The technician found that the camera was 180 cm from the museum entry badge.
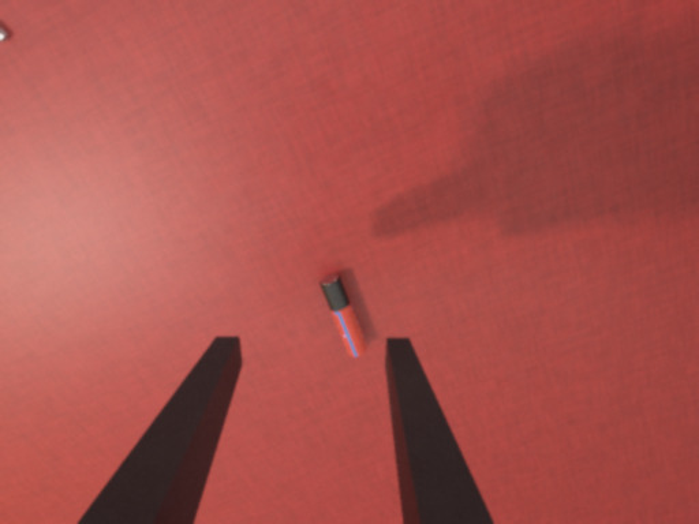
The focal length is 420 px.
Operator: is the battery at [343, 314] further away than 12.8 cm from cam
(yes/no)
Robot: yes
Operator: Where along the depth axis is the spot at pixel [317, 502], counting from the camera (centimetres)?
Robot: 27.4 cm
